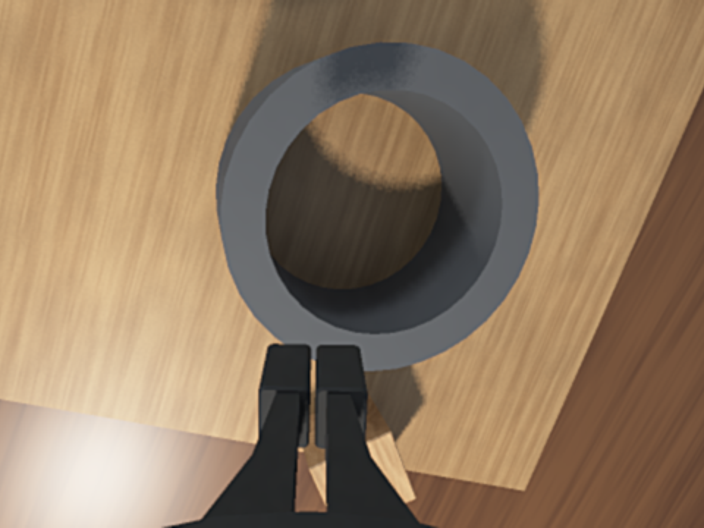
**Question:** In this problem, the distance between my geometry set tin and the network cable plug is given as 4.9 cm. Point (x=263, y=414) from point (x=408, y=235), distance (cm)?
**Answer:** The straight-line distance between point (x=263, y=414) and point (x=408, y=235) is 14.4 cm.

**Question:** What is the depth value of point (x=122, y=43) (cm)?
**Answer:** The camera sees point (x=122, y=43) at a depth of 18.6 cm.

